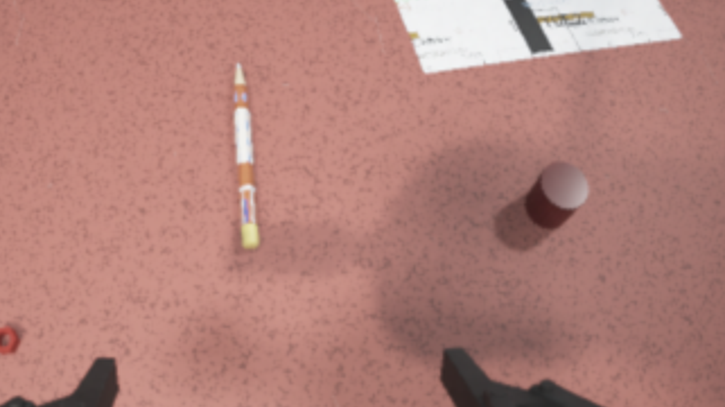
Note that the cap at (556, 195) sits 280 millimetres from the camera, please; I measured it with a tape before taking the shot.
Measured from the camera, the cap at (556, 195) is 280 millimetres away.
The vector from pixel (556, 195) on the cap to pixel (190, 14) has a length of 249 millimetres.
